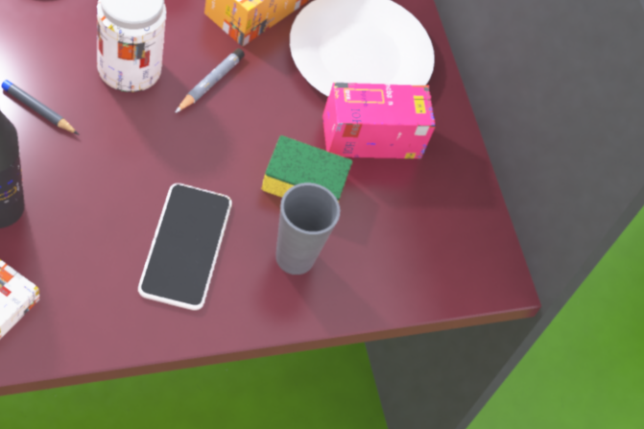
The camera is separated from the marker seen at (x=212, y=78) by 1.4m.
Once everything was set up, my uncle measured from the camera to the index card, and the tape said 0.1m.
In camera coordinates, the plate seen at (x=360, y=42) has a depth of 1.5m.
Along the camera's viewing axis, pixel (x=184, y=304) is 1.3m out.
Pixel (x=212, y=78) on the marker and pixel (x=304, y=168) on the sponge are 0.2m apart.
